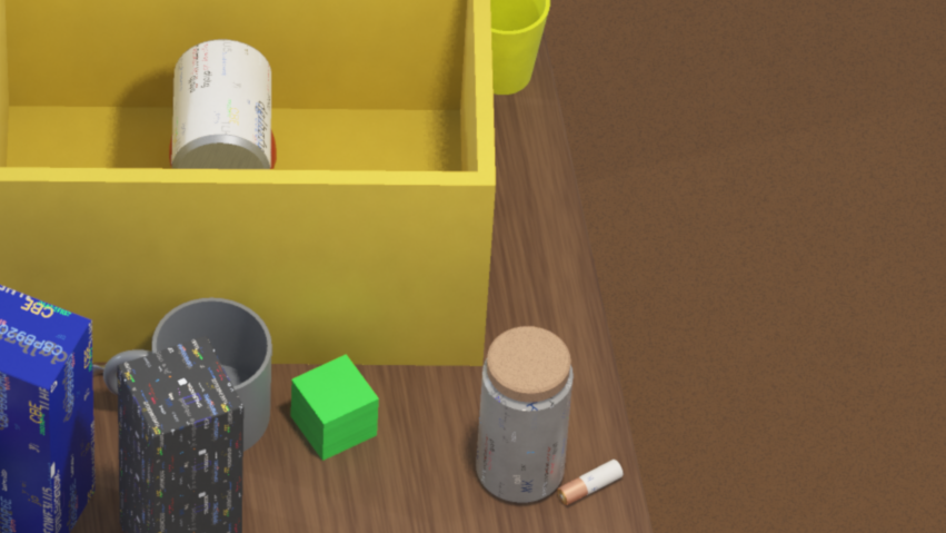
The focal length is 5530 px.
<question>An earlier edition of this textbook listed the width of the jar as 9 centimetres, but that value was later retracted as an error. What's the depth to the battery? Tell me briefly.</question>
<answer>The camera is 411 centimetres from the battery.</answer>
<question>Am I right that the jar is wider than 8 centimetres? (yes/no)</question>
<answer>No</answer>
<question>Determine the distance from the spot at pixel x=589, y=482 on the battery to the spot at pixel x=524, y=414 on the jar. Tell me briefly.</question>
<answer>About 12 centimetres.</answer>
